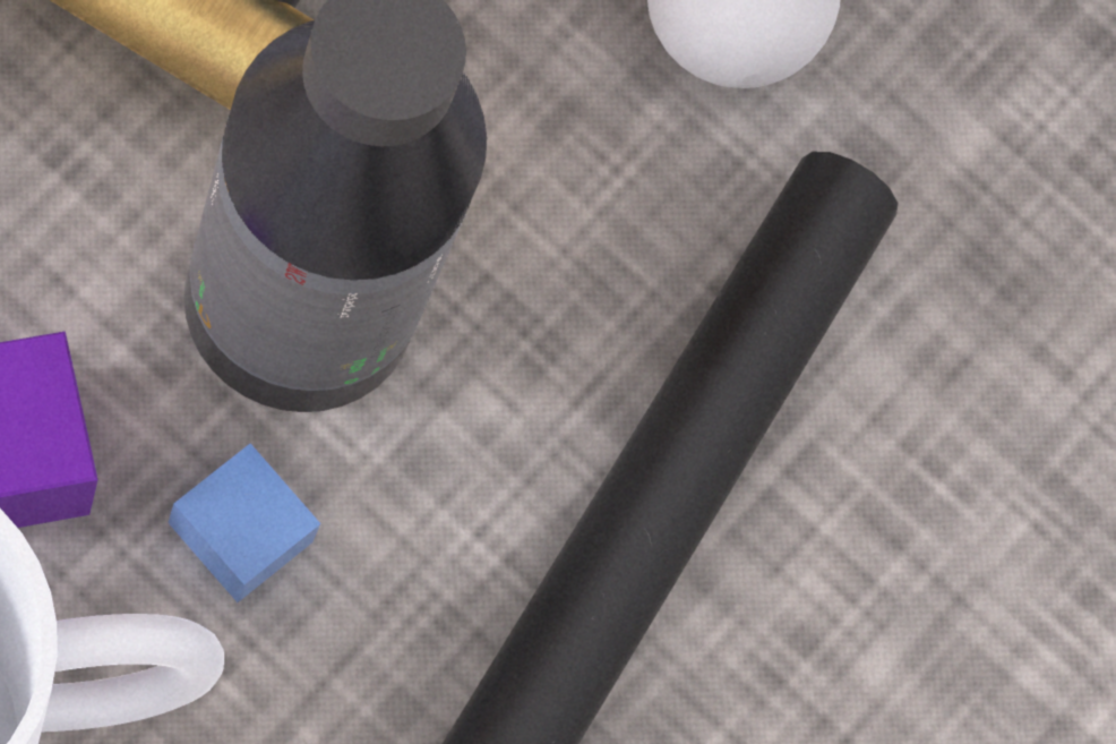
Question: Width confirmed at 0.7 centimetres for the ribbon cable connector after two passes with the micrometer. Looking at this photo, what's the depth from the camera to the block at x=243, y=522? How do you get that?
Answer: Actual size ≈ 2.5 cm
Edges: (200, 560), (286, 485)
Apparent size = √((286 - 200)² + (560 - 485)²) = 114 px
Focal length ≈ 3980 px
Depth = focal length × actual size / apparent size = 3980 × 2.5 / 114 = 87.3 cm
